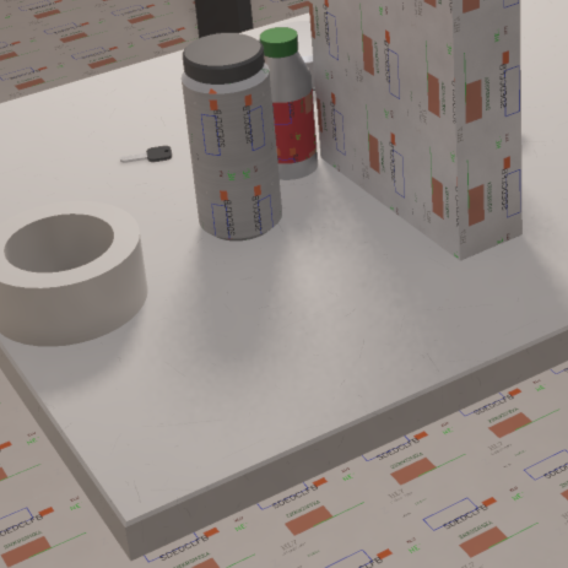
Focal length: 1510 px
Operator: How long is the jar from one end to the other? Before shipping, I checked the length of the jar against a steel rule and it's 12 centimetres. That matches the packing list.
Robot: 12 centimetres.
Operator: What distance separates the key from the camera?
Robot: 96.8 centimetres.
